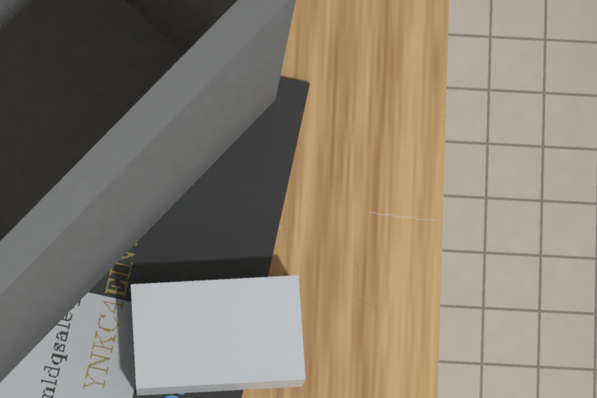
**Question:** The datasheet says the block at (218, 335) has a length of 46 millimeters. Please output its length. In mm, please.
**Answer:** 46 millimeters.

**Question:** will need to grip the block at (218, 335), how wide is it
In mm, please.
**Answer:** 30 millimeters.

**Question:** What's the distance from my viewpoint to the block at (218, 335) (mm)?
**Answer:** 568 millimeters.

